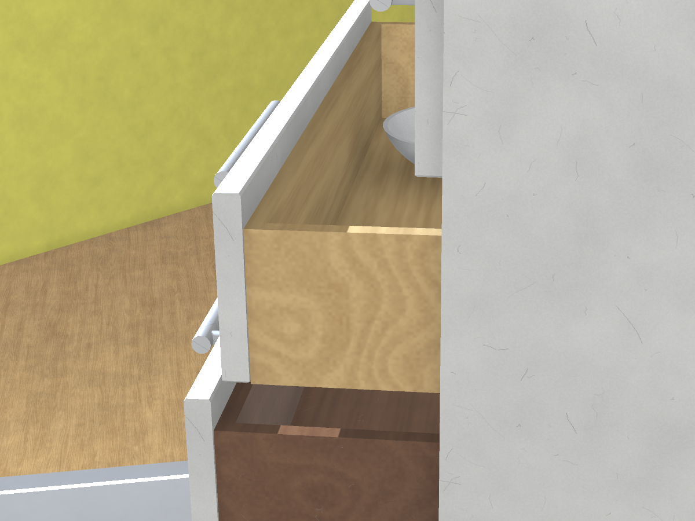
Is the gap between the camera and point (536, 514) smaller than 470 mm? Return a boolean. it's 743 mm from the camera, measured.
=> False
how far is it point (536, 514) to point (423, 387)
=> 95 mm
